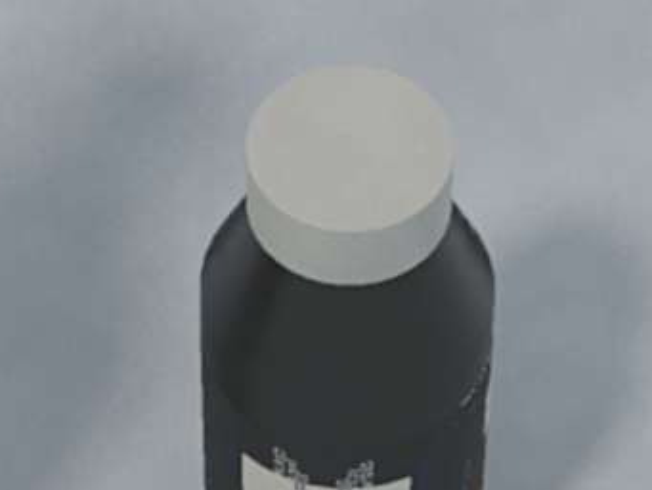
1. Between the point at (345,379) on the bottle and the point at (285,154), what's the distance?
They're about 3.6 cm apart.
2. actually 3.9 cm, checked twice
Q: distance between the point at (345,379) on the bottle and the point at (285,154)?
That's given as 3.9 cm.
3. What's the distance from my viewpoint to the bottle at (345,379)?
That's 69.4 cm.
